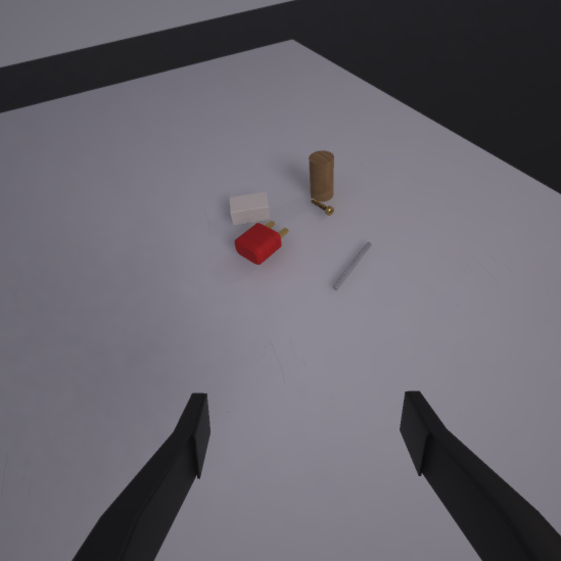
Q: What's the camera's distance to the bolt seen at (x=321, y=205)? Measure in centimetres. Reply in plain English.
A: That's 46.1 cm.
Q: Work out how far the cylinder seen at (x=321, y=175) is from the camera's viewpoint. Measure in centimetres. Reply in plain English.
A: It's roughly 44.9 cm from the lens.
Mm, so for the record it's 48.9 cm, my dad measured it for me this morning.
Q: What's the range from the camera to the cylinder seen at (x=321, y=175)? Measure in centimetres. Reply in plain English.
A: From what you told me, 48.9 cm.
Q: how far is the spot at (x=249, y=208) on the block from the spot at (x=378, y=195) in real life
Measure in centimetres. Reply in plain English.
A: 18.3 cm
